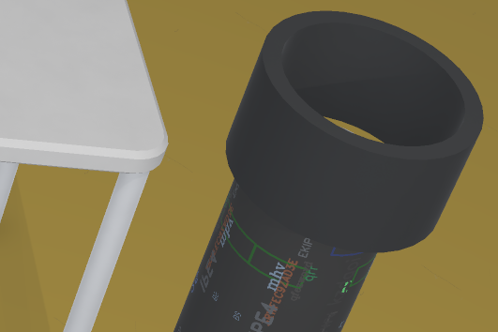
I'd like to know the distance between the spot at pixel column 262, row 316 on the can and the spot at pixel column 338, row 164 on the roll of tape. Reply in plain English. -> Roughly 0.098 m.
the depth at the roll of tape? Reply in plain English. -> Depth: 0.807 m.
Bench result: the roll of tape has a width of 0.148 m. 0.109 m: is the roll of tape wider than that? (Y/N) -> Y.
